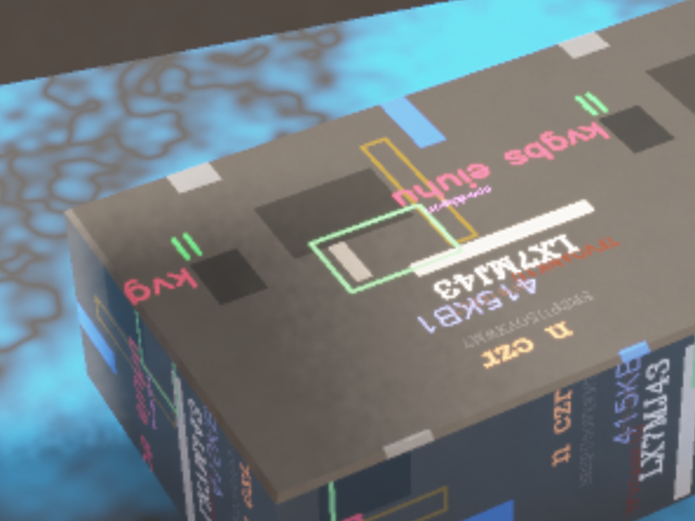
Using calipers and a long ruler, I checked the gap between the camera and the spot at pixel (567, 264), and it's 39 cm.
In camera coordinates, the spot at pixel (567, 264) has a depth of 39 cm.
